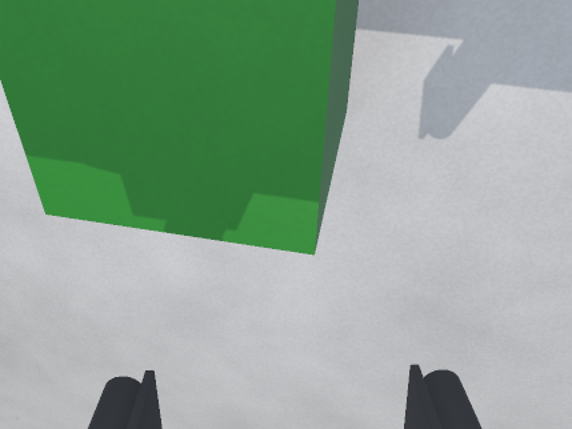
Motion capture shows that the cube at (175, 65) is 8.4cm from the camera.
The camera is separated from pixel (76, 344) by 23.3cm.
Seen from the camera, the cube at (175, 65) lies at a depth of 8.4cm.
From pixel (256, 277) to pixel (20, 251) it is 8.5cm.
